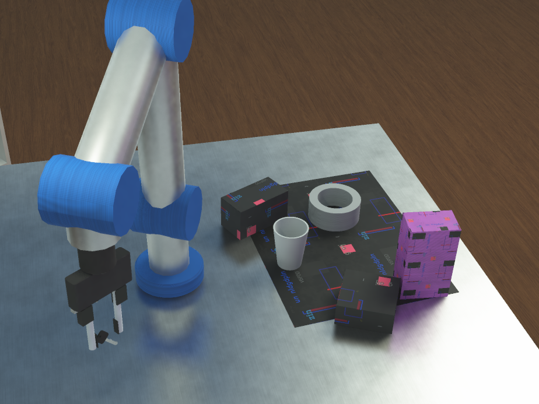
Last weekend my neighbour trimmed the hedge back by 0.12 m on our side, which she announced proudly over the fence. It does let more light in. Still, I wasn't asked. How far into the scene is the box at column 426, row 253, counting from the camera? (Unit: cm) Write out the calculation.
Real size: about 11.1 cm
Edges: (396, 250), (455, 259)
Size in pixels = sqrt((455 - 396)^2 + (259 - 250)^2) = 60 px
Focal length: about 820 px
Depth = focal length * real size / size in pixels = 820 * 11.1 / 60 = 151.7 cm
